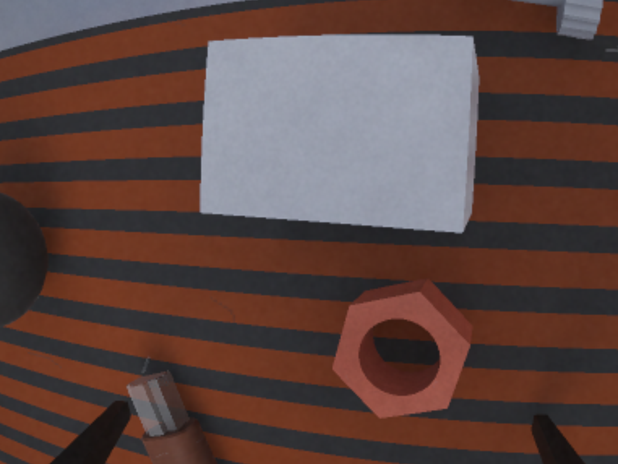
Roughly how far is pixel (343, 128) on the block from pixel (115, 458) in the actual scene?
0.14 m
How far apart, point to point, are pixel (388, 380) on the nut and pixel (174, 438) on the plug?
0.06 m
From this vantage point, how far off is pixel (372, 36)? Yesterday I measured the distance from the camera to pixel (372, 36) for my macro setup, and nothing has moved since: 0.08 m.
0.08 m
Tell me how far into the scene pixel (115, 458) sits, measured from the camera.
0.16 m
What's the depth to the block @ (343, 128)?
0.08 m
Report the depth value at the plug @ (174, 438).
0.14 m
